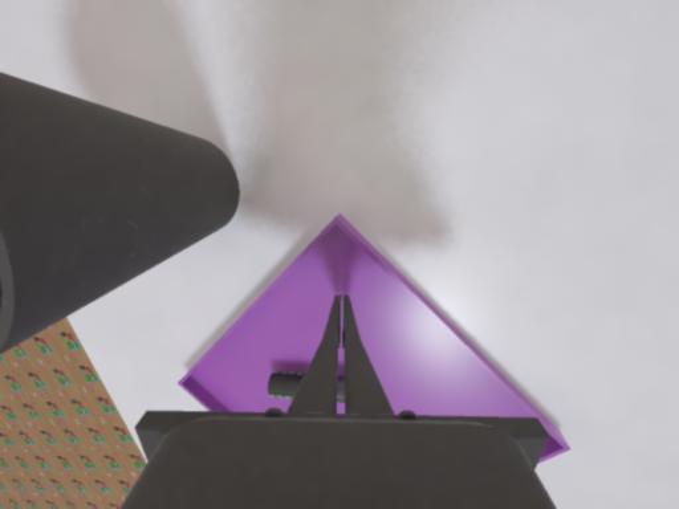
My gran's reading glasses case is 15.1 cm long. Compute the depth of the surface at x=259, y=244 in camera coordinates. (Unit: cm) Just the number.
15.8

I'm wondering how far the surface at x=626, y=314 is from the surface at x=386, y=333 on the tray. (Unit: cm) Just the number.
11.3

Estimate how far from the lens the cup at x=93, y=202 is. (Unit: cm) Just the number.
7

